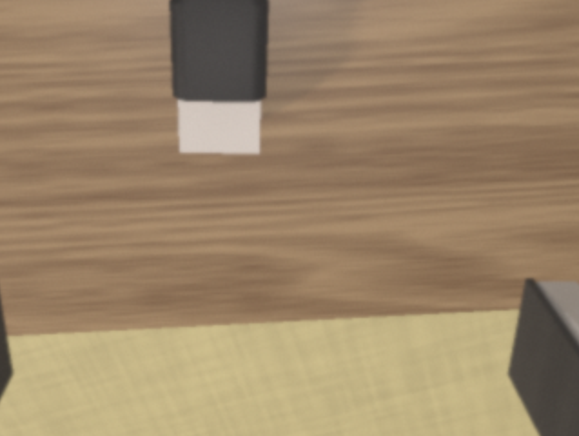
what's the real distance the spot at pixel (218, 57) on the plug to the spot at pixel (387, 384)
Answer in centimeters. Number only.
11.7
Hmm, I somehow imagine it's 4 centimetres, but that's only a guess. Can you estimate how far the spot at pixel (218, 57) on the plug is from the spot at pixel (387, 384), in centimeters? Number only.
11.7
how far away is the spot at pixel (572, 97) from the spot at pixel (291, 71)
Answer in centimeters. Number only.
6.9
